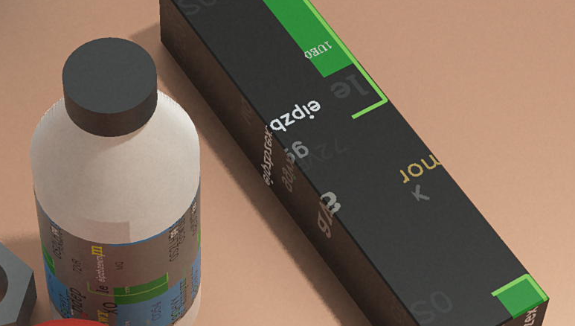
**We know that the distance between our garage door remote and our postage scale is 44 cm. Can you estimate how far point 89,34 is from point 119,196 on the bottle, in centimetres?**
I get 18.2 cm.

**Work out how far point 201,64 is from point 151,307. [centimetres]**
They're about 12 cm apart.

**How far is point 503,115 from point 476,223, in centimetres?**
Looks like 8.7 cm.

